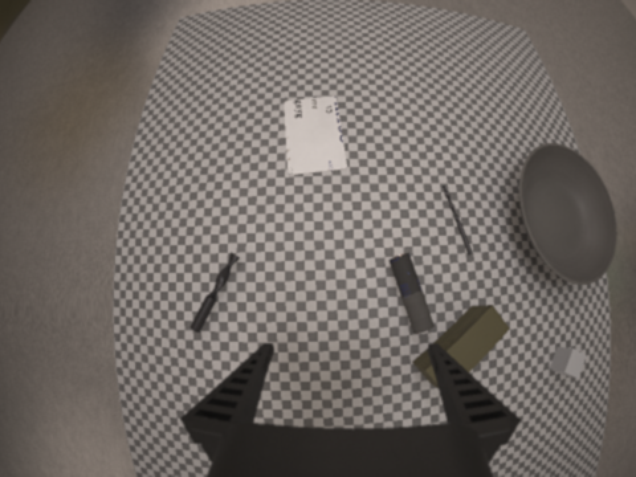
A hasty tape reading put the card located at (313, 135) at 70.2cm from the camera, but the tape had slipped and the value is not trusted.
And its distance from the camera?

27.6cm

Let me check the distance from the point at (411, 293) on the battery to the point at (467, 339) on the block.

5.7cm

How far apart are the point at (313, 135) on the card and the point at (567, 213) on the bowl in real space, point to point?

28.8cm

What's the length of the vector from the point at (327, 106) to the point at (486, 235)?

20.1cm

